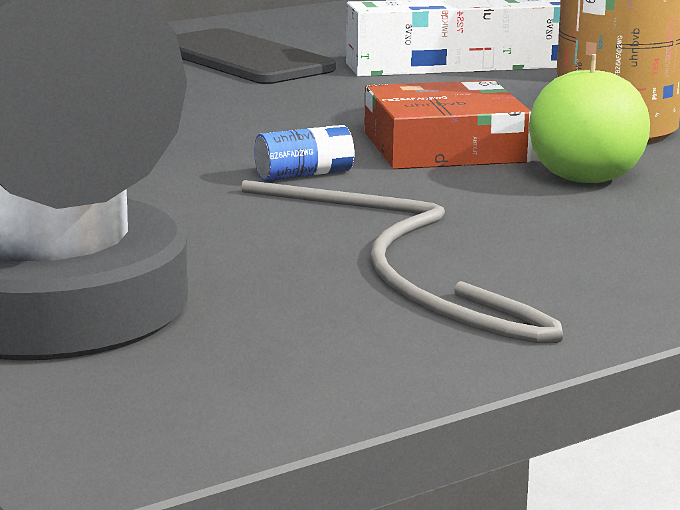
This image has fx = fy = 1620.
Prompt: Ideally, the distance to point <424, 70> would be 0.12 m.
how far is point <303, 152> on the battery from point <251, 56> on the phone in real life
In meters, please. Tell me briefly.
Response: Somewhere around 0.271 m.

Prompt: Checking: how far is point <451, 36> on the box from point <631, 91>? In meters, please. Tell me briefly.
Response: ~0.271 m

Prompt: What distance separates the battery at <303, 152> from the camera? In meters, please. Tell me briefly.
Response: Depth: 0.883 m.

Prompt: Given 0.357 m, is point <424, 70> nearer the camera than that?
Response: No

